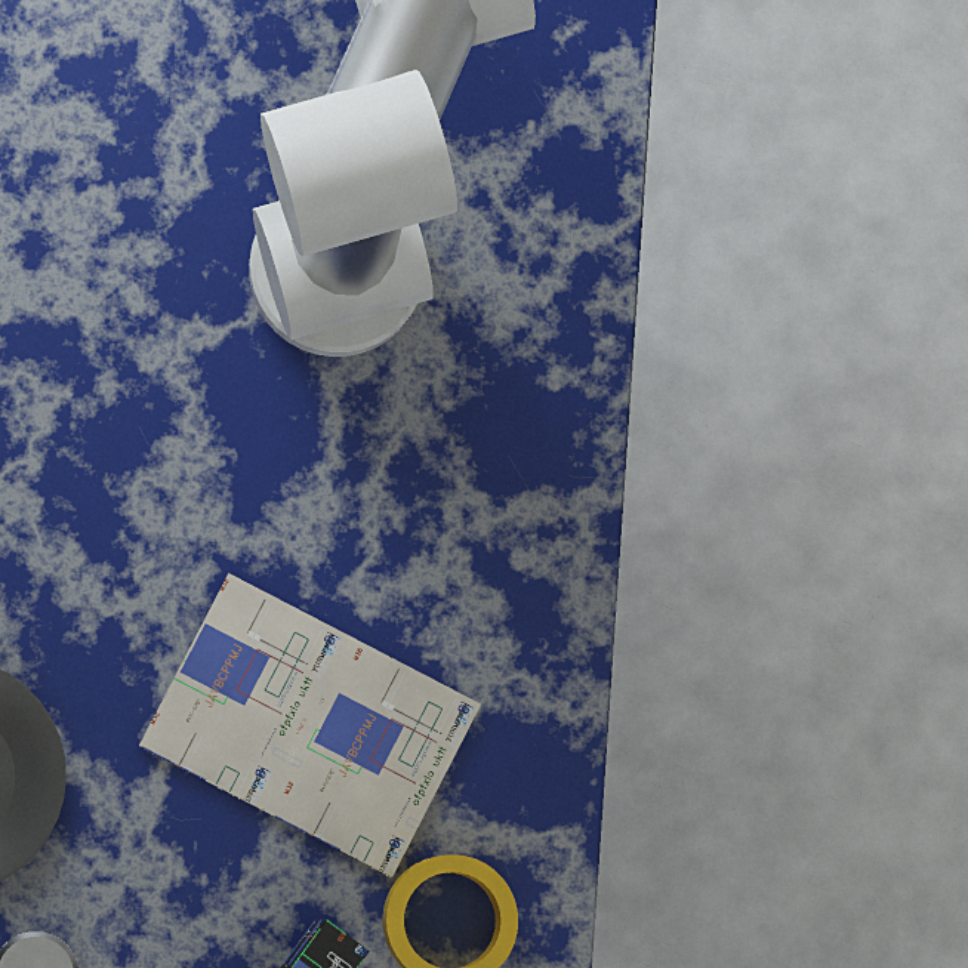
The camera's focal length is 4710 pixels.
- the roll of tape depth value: 3.68 m
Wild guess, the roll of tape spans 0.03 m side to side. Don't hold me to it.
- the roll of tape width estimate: 0.1 m
